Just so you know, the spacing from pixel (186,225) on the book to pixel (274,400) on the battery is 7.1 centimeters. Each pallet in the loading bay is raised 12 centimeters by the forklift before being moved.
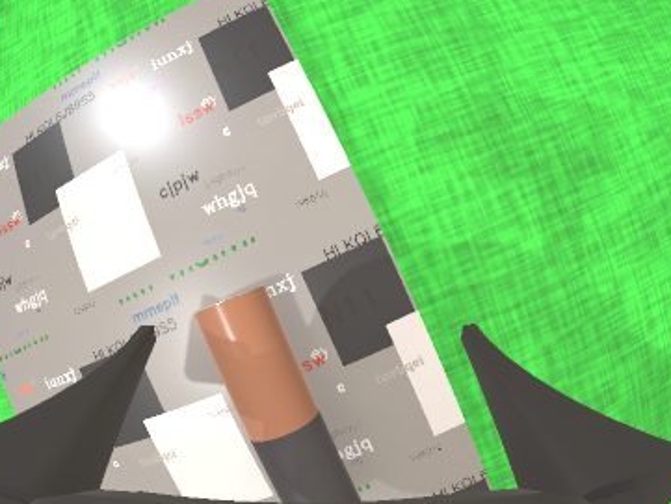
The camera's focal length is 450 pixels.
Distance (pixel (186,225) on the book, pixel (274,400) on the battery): 7.1 centimeters
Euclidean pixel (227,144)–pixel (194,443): 11.5 centimeters
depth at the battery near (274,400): 12.9 centimeters
